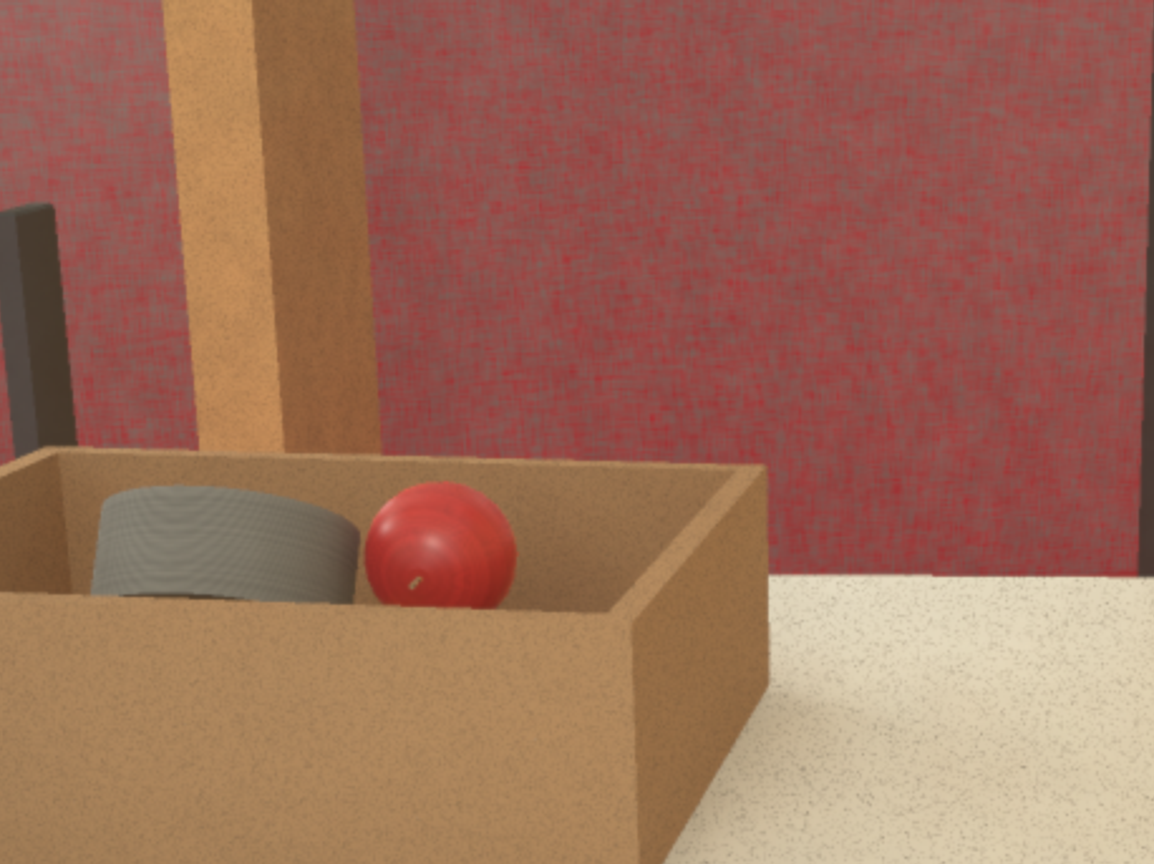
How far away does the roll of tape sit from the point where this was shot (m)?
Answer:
about 0.995 m
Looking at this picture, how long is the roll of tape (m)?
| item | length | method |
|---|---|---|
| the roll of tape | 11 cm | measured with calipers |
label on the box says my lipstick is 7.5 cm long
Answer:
0.11 m
